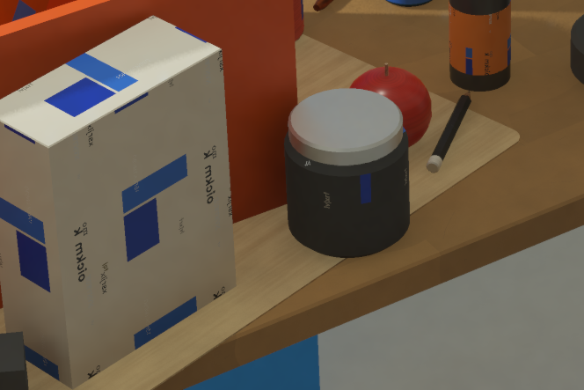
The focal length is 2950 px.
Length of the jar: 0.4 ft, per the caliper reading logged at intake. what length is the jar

0.4 ft

